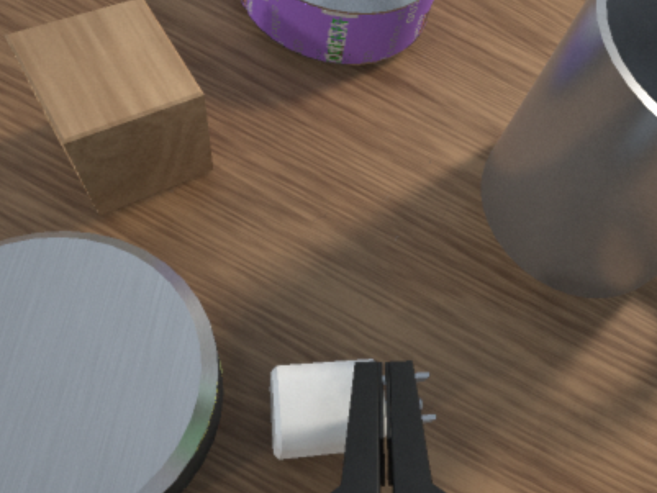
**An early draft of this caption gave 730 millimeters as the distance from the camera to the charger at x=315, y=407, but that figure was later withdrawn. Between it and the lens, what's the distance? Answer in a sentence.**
The distance between the lens and the charger at x=315, y=407 is 155 millimeters.

